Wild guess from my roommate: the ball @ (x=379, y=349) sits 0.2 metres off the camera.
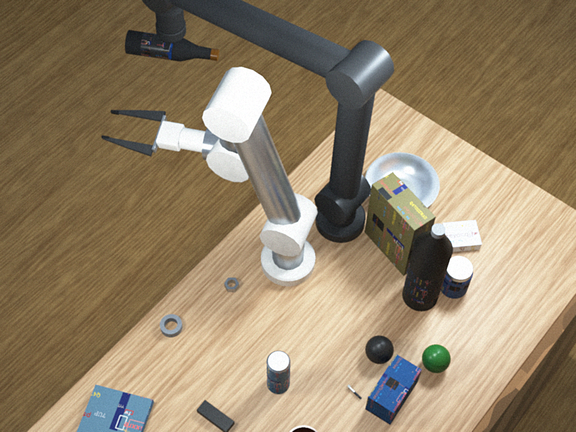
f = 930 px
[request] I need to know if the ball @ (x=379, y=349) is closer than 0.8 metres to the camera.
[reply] No.
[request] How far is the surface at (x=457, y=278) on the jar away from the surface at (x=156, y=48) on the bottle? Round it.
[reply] 0.9 metres.
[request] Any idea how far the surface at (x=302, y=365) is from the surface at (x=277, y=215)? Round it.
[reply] 0.4 metres.
